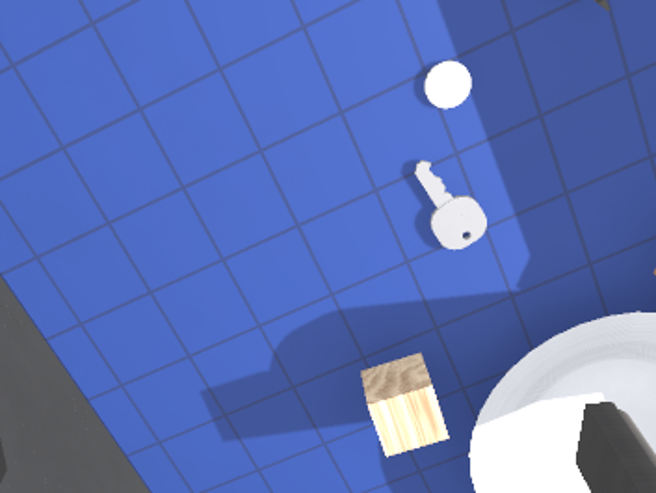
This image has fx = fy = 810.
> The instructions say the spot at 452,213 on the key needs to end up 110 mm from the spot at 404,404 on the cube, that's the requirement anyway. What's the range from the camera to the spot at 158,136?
358 mm
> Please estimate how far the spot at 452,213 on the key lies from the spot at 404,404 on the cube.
92 mm
